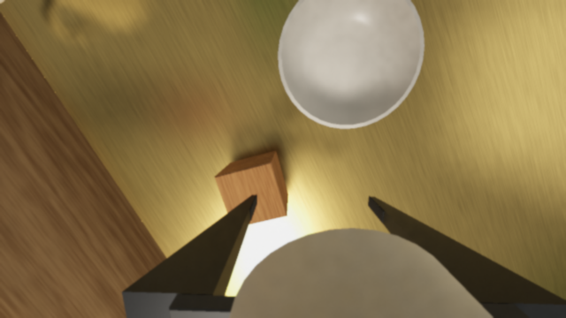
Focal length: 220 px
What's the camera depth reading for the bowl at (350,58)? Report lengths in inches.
about 8.2 inches
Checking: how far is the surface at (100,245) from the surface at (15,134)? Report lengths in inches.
about 9.5 inches
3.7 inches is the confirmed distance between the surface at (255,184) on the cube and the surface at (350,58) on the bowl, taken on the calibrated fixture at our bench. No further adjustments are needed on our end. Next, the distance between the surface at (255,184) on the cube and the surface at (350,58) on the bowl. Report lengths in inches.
3.7 inches
